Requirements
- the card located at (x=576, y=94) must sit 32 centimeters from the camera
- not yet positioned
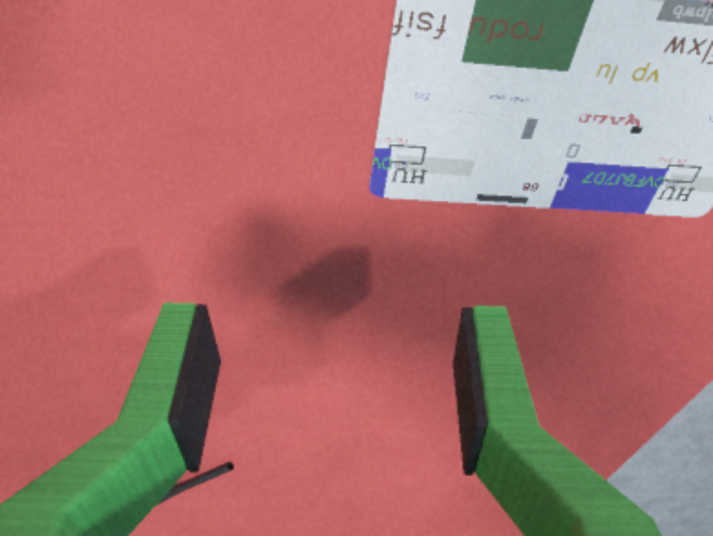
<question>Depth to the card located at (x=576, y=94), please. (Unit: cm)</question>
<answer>14 centimeters</answer>
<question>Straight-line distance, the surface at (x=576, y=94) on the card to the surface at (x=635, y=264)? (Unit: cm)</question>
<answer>6 centimeters</answer>
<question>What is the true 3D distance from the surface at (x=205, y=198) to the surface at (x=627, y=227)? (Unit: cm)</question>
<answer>11 centimeters</answer>
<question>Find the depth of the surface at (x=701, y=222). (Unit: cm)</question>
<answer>16 centimeters</answer>
